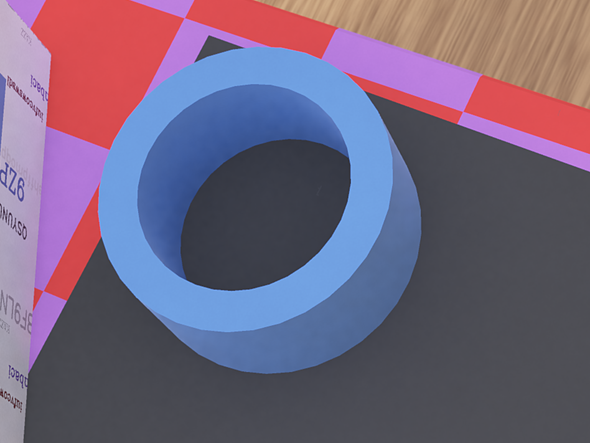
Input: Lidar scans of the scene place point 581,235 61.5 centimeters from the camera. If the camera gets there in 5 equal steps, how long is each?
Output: 12.3 centimeters
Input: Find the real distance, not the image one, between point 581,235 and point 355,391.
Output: 9 centimeters
